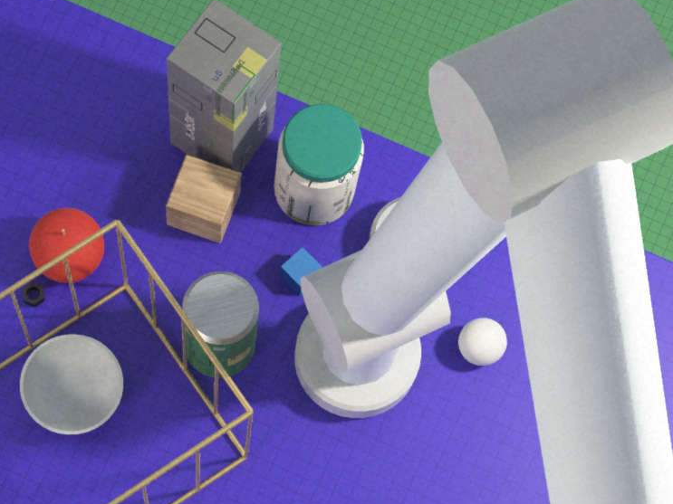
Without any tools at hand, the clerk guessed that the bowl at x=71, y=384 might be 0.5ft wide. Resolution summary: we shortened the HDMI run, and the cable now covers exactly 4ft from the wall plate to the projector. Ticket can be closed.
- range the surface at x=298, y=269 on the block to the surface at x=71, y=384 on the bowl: 0.8ft
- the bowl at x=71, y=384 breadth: 0.3ft
